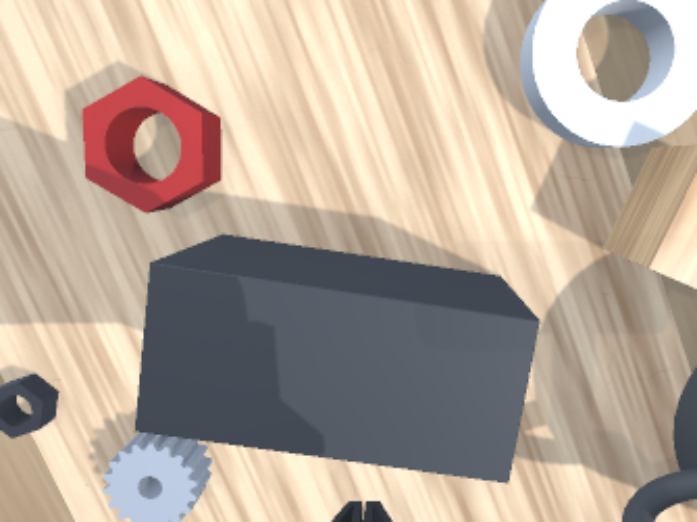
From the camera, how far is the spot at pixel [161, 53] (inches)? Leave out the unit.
8.2
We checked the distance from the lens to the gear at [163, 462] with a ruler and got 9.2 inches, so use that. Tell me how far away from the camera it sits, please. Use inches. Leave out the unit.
9.2
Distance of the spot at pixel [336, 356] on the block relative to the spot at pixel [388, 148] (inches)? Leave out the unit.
3.6
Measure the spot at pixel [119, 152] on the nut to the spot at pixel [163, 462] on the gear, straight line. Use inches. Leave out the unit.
4.7
